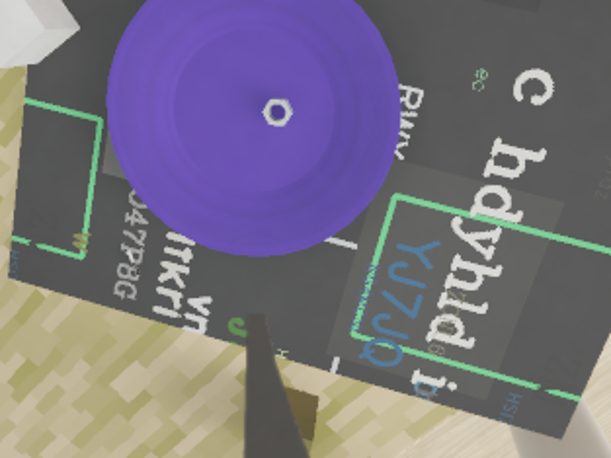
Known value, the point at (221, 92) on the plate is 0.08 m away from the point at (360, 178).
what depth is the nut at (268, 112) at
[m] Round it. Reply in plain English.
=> 0.29 m from the camera.
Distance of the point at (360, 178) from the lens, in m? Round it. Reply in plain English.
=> The camera is 0.29 m from the point at (360, 178).
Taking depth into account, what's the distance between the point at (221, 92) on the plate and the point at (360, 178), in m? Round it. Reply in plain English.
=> 0.08 m
